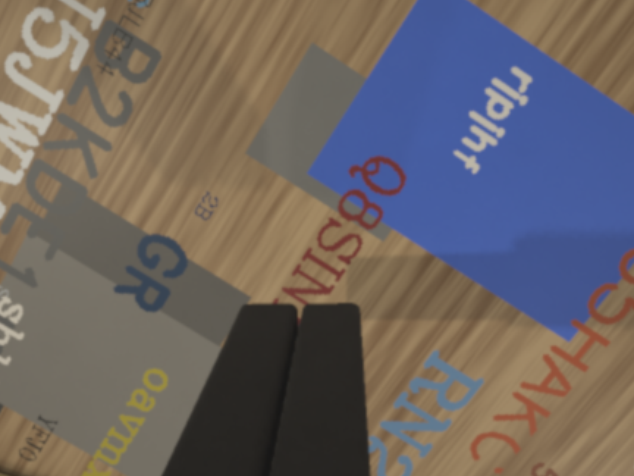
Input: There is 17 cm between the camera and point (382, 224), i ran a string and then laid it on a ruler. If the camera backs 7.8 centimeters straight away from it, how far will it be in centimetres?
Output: That would be 24.8 centimeters.
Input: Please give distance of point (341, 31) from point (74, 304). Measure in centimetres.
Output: The Euclidean distance from point (341, 31) to point (74, 304) measures 12.9 centimeters.
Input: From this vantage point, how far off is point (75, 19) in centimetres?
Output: The z-distance from the camera to point (75, 19) is 16.2 centimeters.
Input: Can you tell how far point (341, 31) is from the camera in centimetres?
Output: Seen from the camera, point (341, 31) lies at a depth of 15.5 centimeters.
